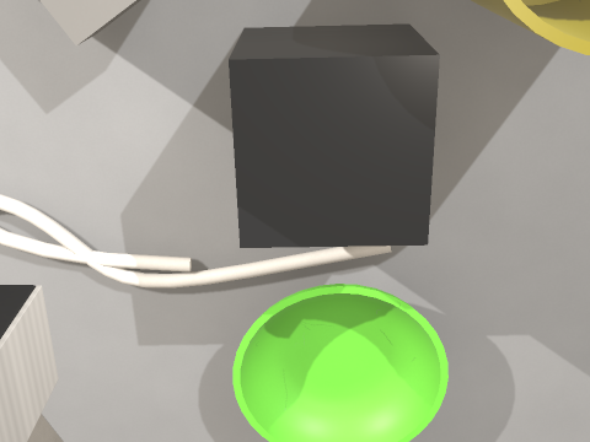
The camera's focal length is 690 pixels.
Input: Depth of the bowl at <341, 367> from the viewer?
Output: 0.291m
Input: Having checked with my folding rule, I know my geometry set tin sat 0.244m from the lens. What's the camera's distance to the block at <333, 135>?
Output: 0.194m
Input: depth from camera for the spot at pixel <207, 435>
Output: 0.312m
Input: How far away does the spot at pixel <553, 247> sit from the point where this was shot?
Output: 0.272m
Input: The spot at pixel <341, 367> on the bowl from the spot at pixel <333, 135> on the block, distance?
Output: 0.13m
